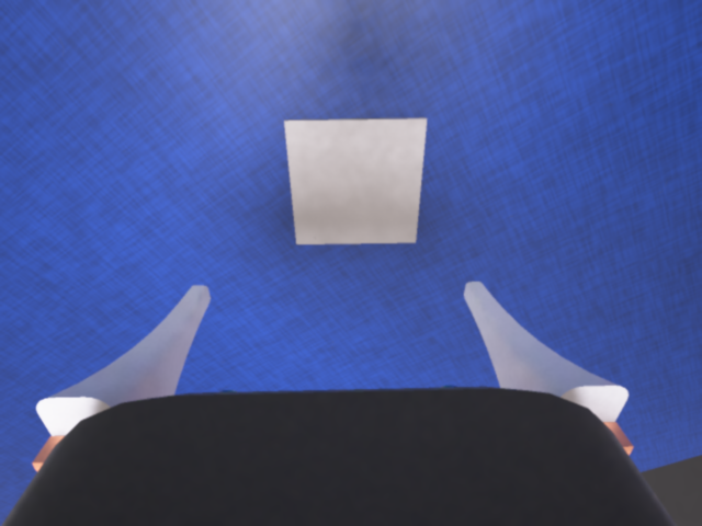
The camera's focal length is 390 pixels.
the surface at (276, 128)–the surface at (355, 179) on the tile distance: 0.045 m
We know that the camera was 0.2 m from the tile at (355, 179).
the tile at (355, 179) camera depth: 0.2 m
